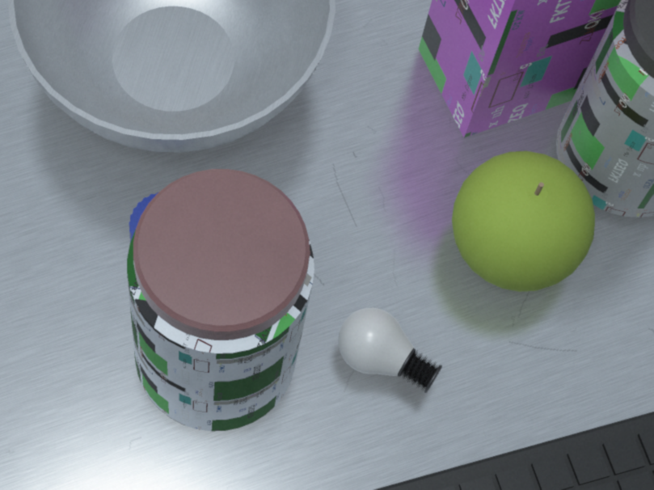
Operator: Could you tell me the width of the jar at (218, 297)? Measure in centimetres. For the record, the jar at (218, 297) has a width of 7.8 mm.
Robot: It looks closer to 7.8 cm, so I'd double-check that 7.8 mm.
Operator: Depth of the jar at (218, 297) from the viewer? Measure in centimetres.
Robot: about 62.2 cm
